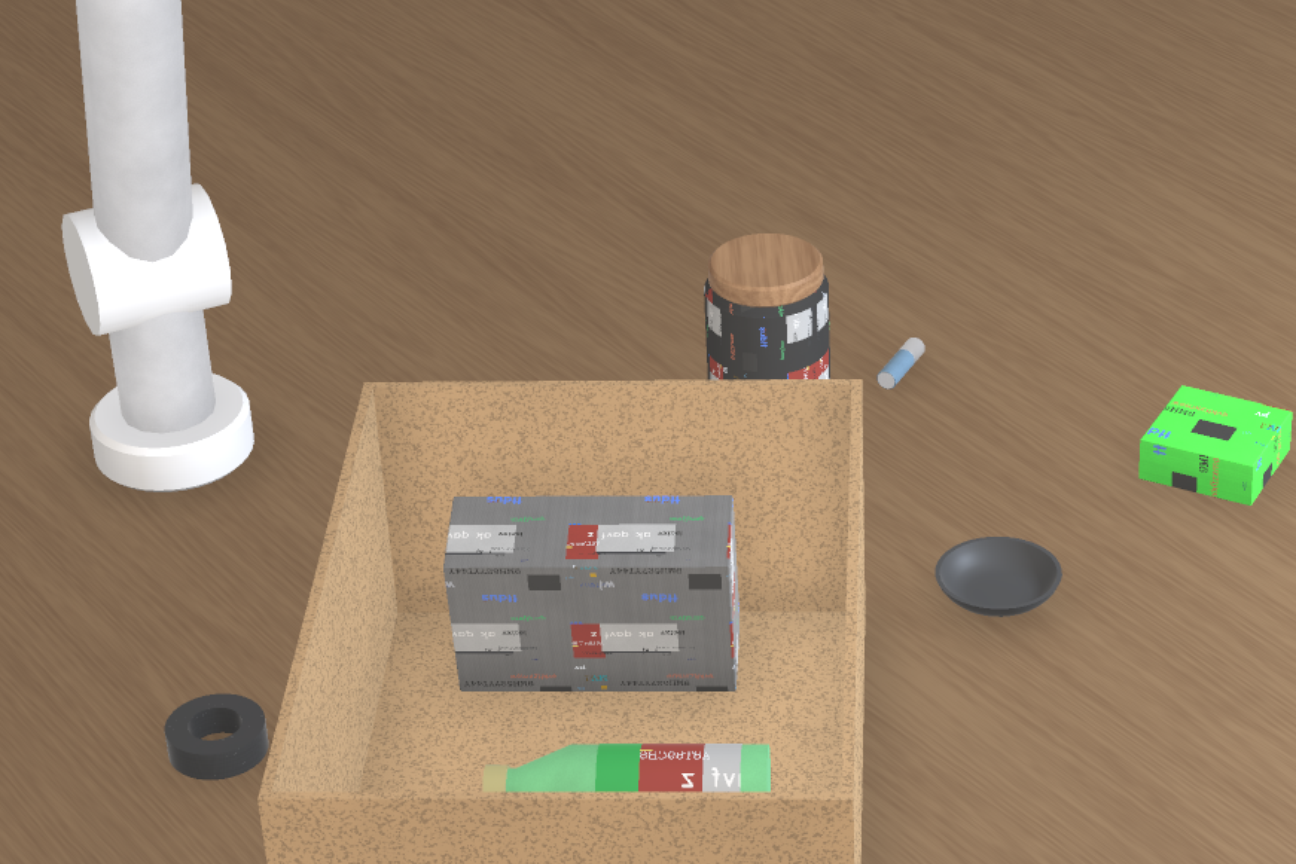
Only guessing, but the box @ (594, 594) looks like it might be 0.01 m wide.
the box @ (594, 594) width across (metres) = 0.12
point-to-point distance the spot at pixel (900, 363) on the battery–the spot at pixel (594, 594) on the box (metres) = 0.42
